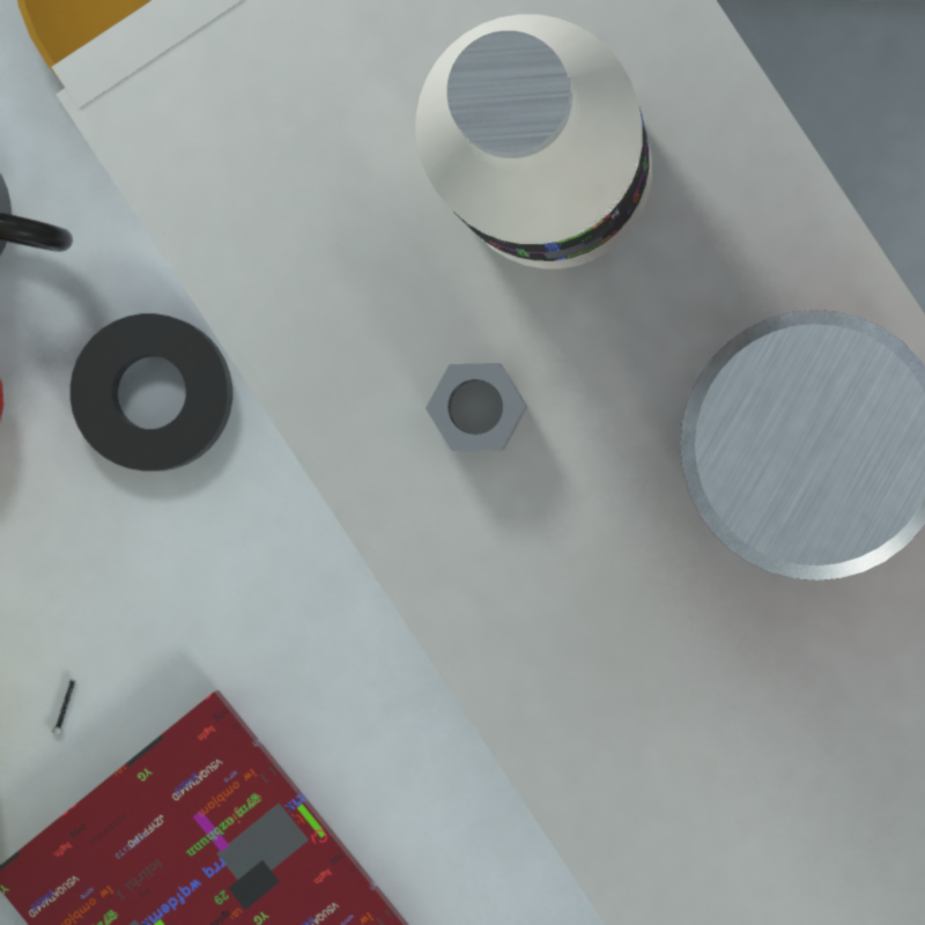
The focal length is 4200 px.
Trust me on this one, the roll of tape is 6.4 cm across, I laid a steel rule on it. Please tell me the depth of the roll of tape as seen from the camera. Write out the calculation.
Real size ≈ 6.4 cm (as stated)
Endpoints: (69, 392), (231, 392)
Apparent size = 231 − 69 = 162 px
Distance = focal length × real size ÷ apparent size = 4200 × 6.4 ÷ 162 = 165.9 cm
